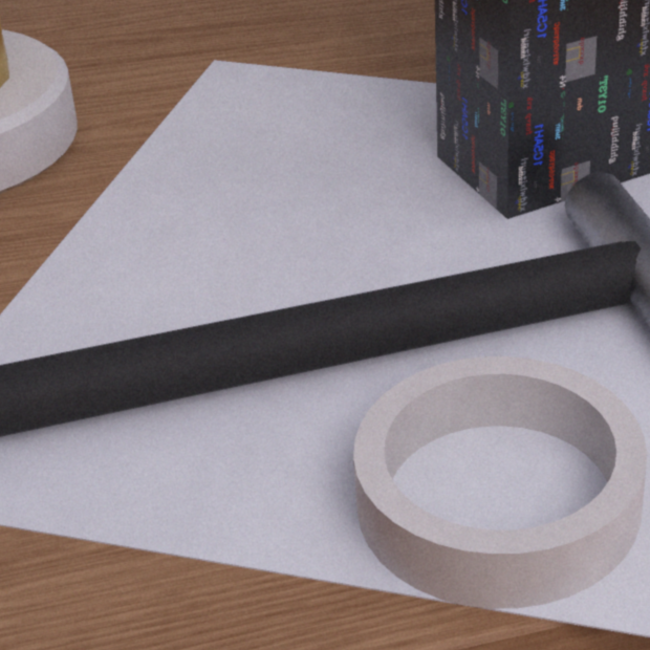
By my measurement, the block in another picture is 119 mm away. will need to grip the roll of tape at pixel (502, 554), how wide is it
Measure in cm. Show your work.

Depth ≈ 45.1 cm
Opposite edges: (355, 482), (644, 482)
Span in pixels = 644 − 355 = 289 px
Focal length ≈ 1420 px
Real span = depth × span in pixels ÷ focal length = 45.1 × 289 ÷ 1420 = 9.2 cm
